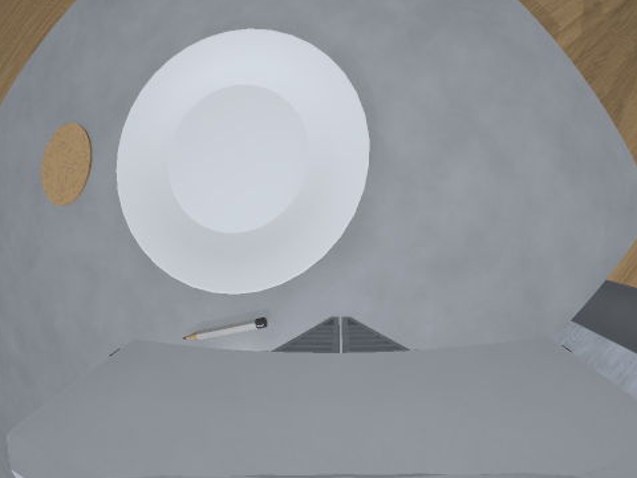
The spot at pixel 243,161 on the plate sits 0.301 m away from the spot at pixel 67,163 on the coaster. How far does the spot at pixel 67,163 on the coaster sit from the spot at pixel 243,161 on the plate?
0.301 m
